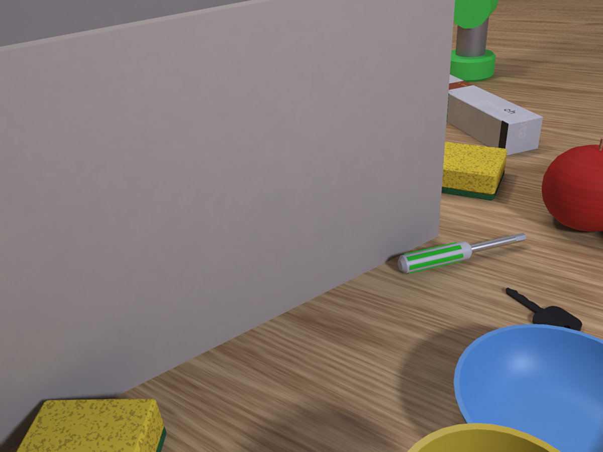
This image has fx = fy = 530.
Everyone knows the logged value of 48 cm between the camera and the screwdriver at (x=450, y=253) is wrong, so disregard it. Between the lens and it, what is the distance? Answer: 42.7 cm
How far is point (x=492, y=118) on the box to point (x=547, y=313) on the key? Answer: 29.8 cm
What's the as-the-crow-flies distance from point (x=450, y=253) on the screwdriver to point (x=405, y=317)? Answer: 7.5 cm
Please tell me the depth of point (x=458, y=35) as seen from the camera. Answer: 82.4 cm
